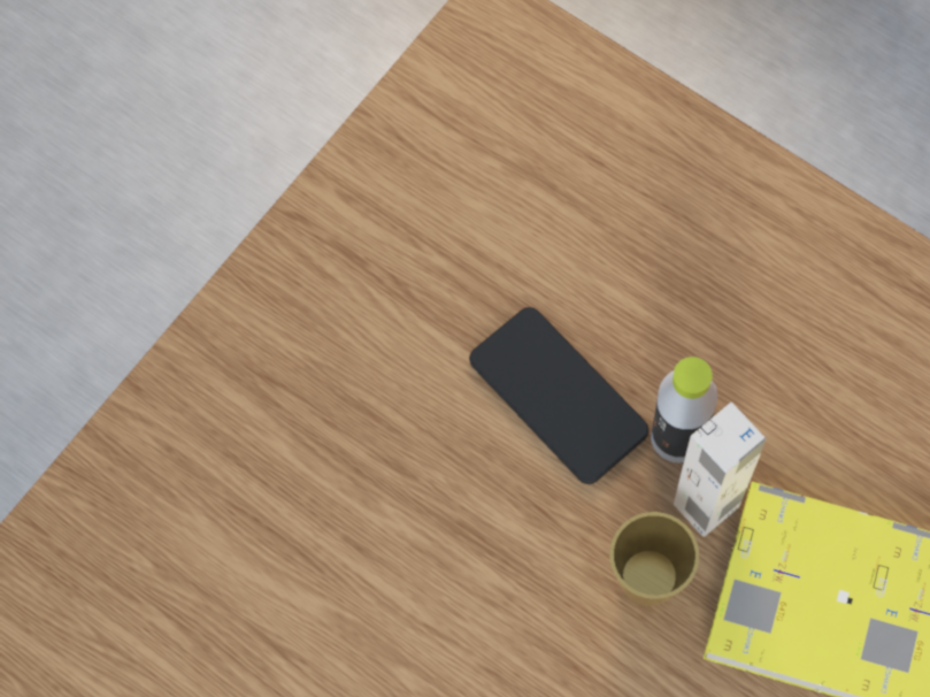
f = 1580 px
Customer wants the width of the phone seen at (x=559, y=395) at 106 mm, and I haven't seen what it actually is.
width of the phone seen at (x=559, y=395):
77 mm.
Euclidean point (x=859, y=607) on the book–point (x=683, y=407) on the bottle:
224 mm.
